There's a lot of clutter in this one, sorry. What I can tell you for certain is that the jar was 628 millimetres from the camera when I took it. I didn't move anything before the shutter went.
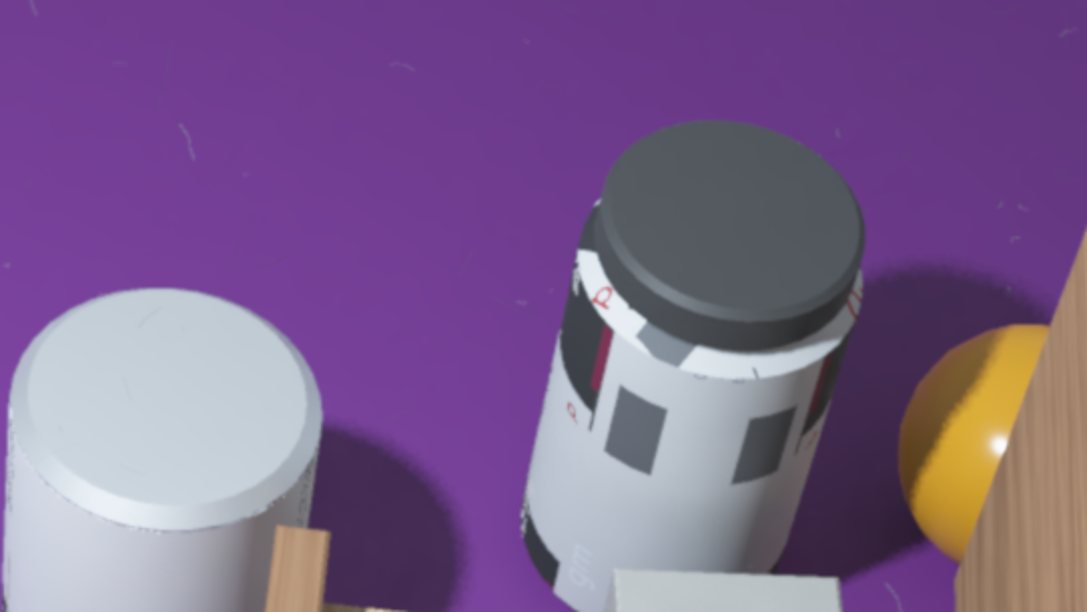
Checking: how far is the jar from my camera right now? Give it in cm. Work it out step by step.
Depth ≈ 62.8 cm (your figure)
No estimate is needed, so the answer is 62.8 cm.
